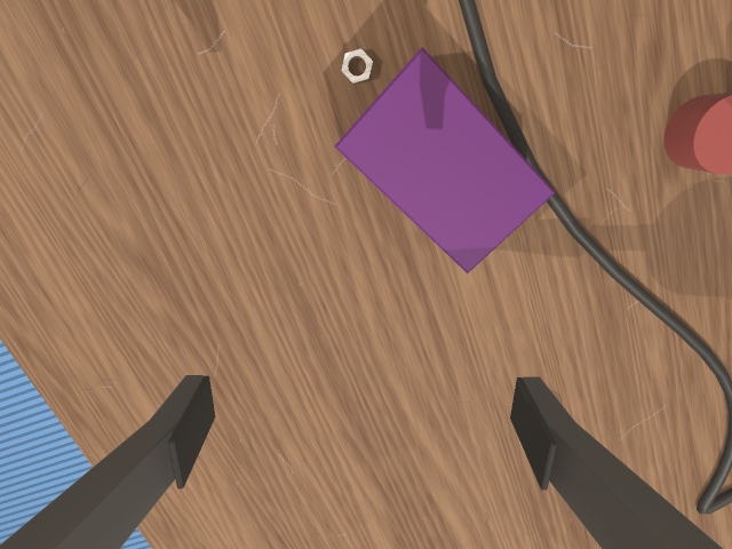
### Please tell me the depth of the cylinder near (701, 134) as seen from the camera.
around 7.8 inches

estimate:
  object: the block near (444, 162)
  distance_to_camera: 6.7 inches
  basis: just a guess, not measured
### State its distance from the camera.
around 7.2 inches

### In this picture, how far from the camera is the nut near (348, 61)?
around 8 inches

